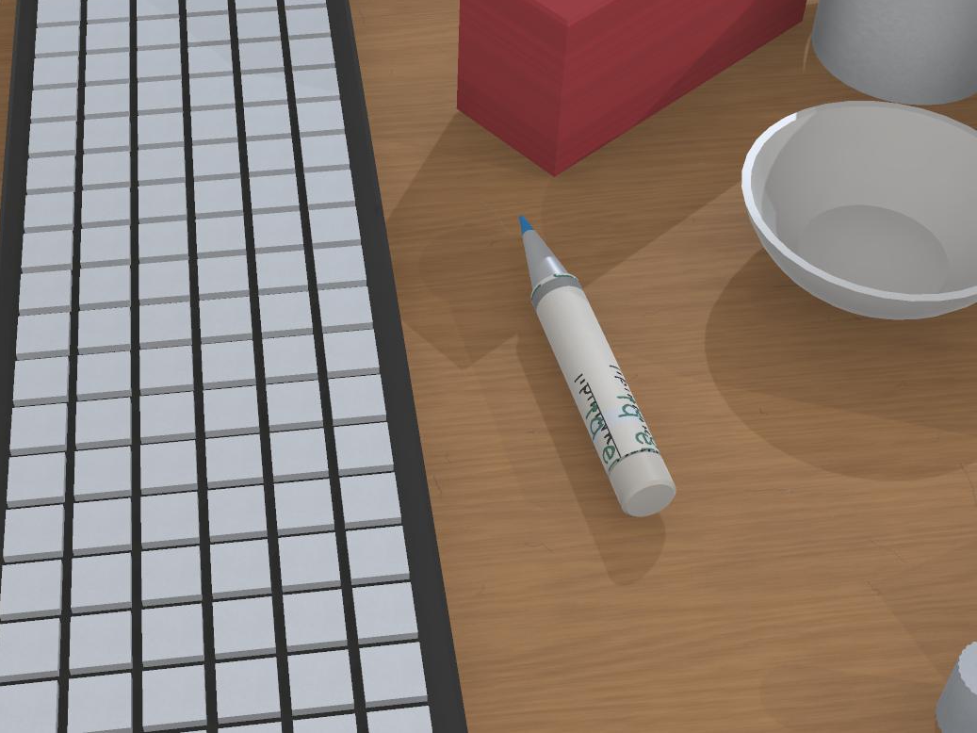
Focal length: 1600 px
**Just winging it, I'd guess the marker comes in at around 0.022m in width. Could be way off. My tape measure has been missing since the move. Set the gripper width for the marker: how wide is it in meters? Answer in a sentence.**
The marker has a width of 0.016m.

